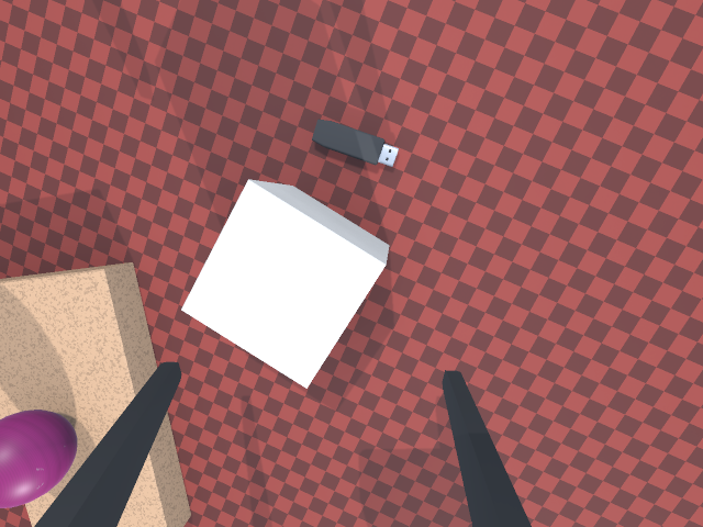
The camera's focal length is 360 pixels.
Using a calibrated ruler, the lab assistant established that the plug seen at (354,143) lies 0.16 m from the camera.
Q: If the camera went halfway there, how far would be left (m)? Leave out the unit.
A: 0.08
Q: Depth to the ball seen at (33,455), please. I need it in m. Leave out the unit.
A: 0.157
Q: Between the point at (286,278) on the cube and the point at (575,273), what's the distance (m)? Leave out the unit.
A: 0.129
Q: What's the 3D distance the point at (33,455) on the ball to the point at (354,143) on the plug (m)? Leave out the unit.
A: 0.193
